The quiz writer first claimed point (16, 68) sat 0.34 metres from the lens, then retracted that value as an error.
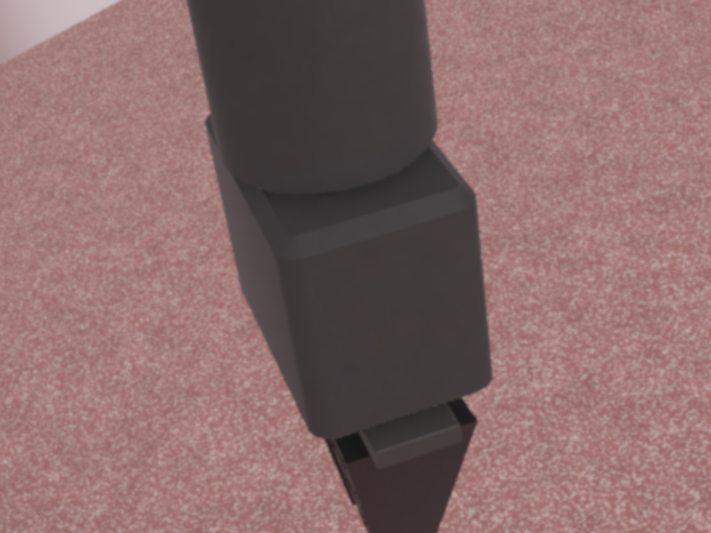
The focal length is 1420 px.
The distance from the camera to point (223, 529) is 2.06 metres.
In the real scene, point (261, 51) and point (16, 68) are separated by 3.99 metres, point to point.
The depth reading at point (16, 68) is 4.14 metres.
